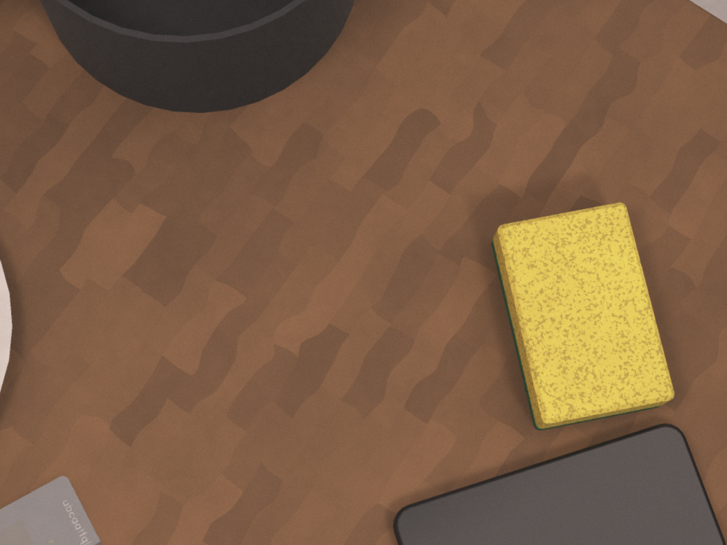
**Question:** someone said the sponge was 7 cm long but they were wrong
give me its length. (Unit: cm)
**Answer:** 9.7 cm

